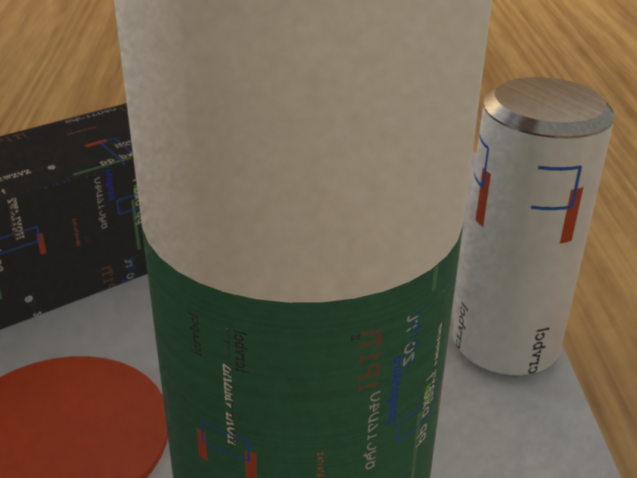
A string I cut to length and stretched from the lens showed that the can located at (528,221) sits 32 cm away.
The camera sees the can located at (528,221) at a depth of 32 cm.
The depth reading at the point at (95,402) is 34.7 cm.
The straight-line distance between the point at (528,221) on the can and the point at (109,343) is 19.7 cm.
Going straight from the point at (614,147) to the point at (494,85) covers 11.9 cm.
